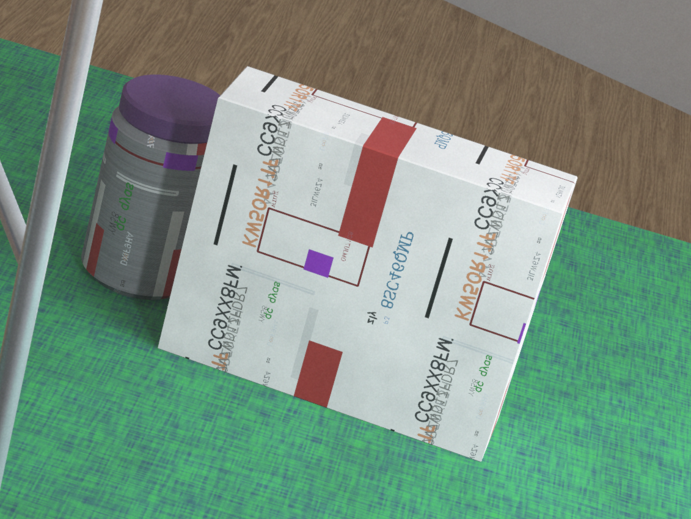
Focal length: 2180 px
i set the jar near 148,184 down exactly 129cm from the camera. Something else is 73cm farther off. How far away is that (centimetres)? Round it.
202cm
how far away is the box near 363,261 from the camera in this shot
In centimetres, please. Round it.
123cm
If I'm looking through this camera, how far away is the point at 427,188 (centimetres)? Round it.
120cm
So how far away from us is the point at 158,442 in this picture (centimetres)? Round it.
120cm
